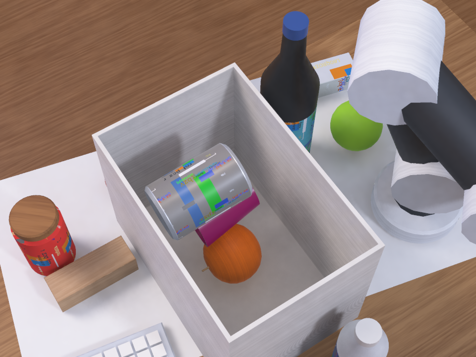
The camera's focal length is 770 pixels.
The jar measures 6.3 centimetres across.
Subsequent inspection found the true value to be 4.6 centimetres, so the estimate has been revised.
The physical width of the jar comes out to 4.6 centimetres.
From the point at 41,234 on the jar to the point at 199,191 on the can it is 15.7 centimetres.
